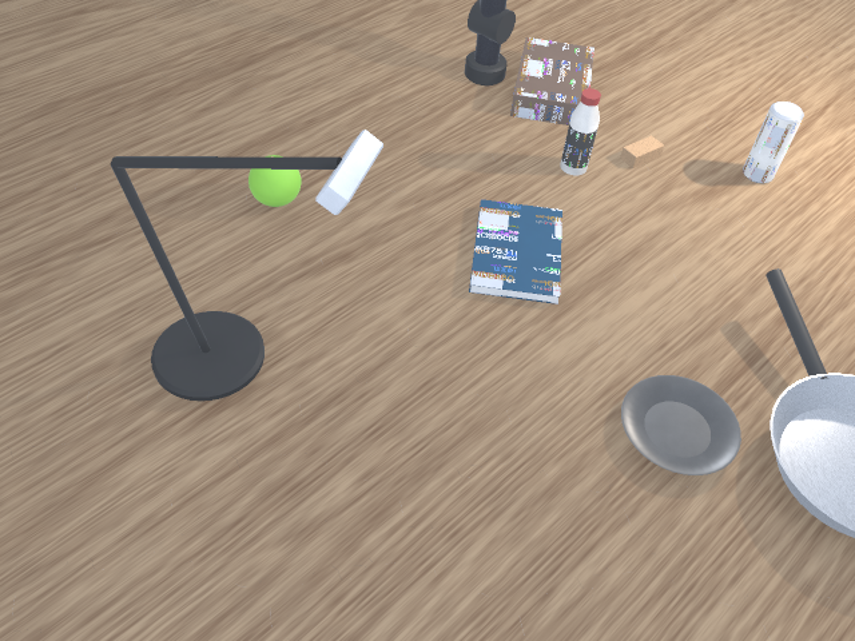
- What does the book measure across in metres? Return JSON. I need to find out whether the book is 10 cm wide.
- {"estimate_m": 0.13}
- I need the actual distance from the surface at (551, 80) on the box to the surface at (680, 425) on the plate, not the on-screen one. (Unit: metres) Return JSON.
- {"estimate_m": 0.723}
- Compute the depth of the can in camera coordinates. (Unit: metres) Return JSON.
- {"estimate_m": 1.315}
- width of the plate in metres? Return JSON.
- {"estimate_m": 0.151}
